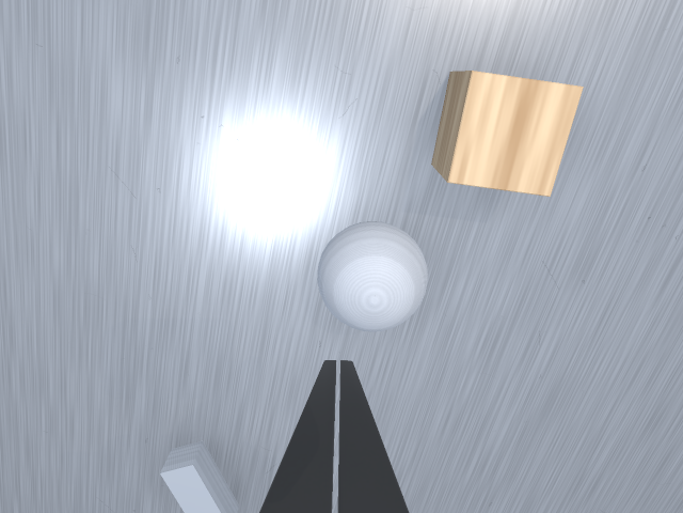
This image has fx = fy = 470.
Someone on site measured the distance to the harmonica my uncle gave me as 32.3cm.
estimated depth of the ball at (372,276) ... 21.3cm
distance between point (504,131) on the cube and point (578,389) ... 19cm
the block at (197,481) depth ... 30.4cm
